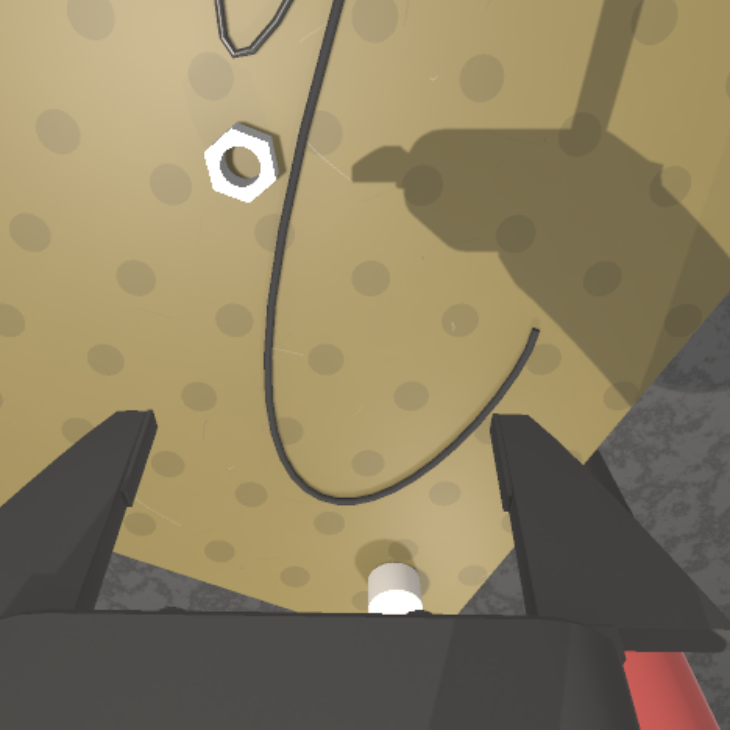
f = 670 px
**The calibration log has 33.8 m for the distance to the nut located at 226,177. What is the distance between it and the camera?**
Roughly 33.8 cm. The 33.8 m figure must have the wrong number or unit.

